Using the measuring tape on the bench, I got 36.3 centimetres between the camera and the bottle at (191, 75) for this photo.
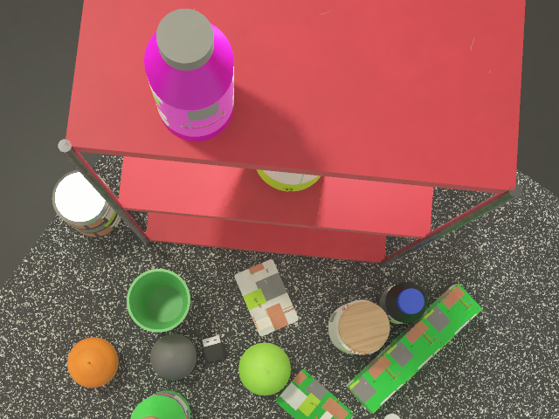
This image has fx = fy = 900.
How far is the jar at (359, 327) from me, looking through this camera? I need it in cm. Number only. 77.1
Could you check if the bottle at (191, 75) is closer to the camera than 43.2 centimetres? Yep.
